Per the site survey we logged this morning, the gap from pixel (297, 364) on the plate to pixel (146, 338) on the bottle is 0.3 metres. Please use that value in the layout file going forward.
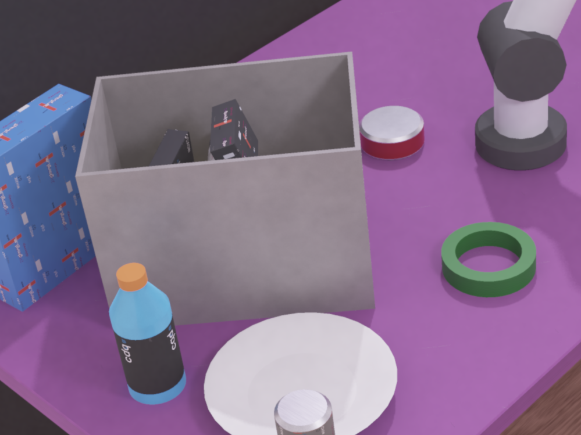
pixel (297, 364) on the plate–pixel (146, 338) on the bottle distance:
0.3 metres.
